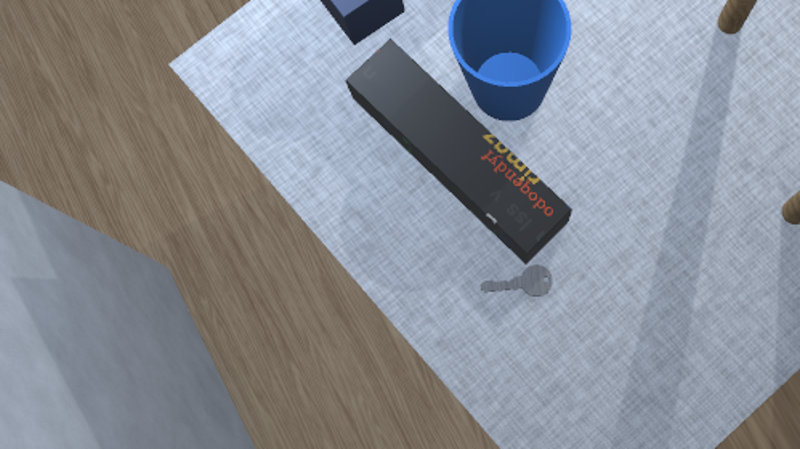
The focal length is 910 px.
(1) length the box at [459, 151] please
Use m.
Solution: 0.185 m
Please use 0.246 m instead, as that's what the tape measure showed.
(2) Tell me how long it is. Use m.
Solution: 0.246 m
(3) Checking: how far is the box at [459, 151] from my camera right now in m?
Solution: 0.856 m
